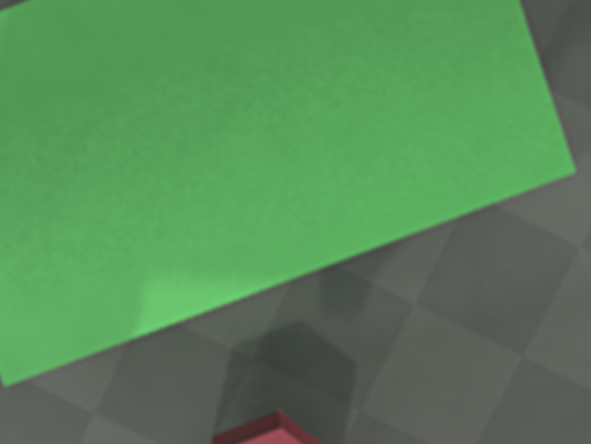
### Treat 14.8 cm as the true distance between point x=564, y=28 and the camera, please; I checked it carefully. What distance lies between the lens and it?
14.8 cm

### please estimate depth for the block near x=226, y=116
10.9 cm

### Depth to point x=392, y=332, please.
14.5 cm

